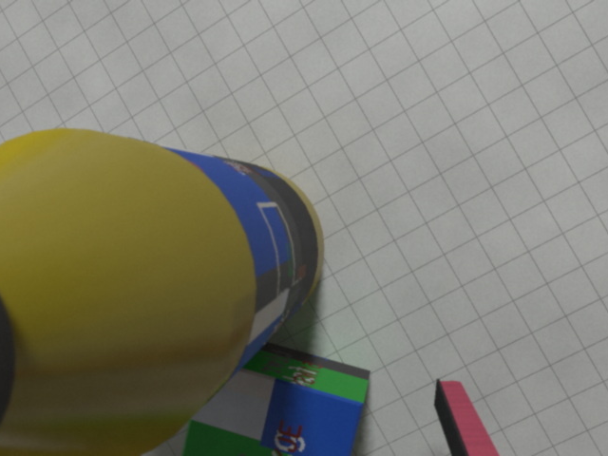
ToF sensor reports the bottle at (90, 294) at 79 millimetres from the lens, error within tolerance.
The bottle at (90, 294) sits 79 millimetres from the camera.
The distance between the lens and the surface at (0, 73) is 225 millimetres.
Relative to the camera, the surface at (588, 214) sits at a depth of 193 millimetres.
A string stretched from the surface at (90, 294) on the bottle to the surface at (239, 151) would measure 137 millimetres.
